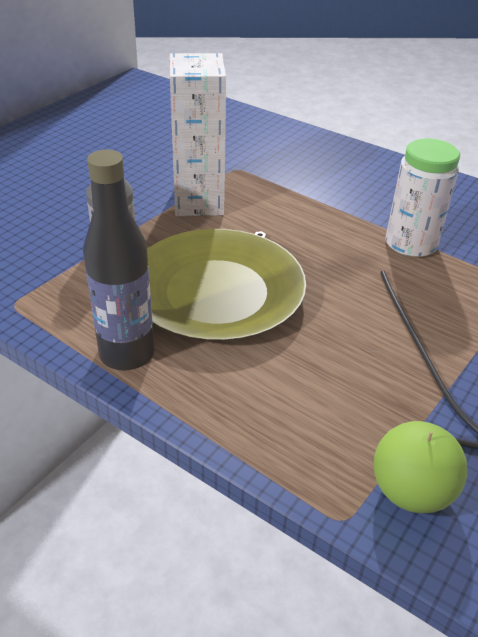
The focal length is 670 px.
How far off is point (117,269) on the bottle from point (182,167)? 30.4 centimetres
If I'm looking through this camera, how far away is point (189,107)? 82.7 centimetres
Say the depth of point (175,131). 84.6 centimetres
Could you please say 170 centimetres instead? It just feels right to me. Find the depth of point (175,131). 84.6 centimetres
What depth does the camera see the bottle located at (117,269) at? 61.9 centimetres
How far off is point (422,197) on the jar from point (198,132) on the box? 28.9 centimetres
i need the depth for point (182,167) 88 centimetres
